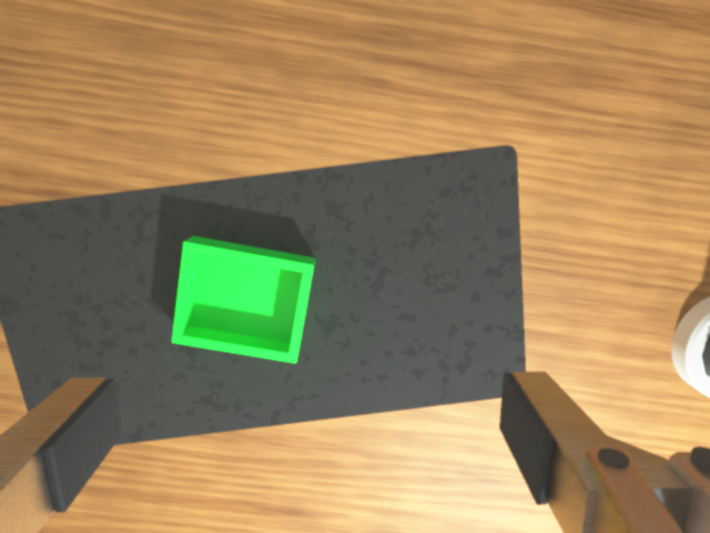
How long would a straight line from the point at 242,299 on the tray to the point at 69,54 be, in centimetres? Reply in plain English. ~21.4 centimeters
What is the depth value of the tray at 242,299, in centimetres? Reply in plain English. Close to 39.9 centimeters.
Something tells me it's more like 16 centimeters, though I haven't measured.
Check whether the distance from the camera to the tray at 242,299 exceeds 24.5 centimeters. yes
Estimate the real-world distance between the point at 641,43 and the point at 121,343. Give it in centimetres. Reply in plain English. About 45.9 centimeters.
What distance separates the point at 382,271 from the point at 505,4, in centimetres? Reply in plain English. Somewhere around 21.2 centimeters.
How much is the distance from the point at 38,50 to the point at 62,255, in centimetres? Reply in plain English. I get 14.9 centimeters.
